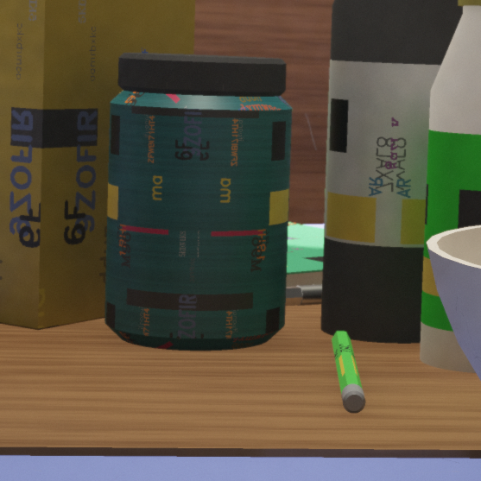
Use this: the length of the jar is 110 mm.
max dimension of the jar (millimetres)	110
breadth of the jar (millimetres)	69
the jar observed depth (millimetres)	587
